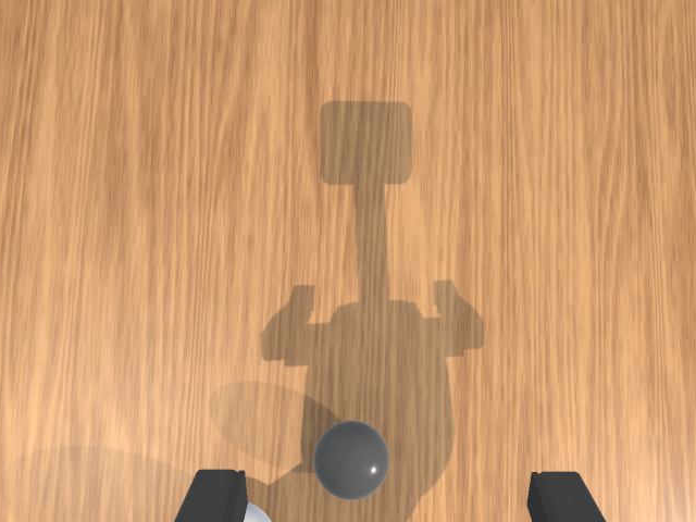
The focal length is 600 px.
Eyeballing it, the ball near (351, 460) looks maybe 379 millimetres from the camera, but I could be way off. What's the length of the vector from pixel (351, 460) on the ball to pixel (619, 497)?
202 millimetres.
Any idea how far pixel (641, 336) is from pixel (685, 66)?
207 millimetres.
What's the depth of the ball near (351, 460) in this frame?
318 millimetres.
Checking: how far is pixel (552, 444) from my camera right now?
389 millimetres.
